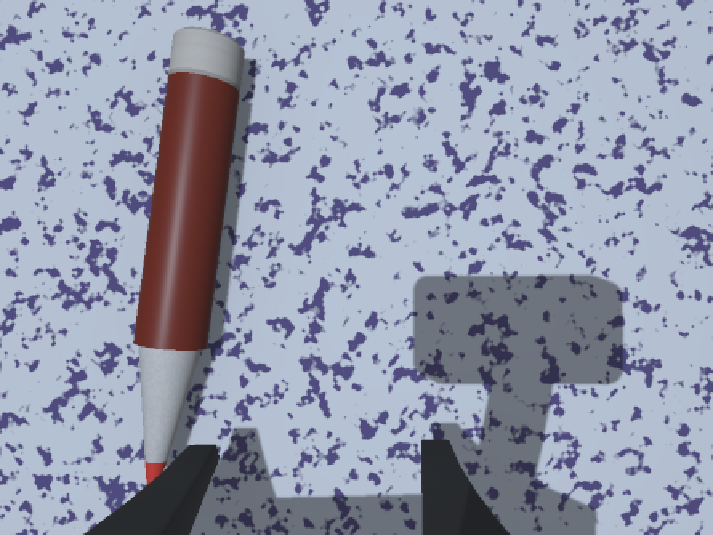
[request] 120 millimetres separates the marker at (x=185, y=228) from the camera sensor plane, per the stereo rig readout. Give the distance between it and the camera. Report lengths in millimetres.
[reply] 120
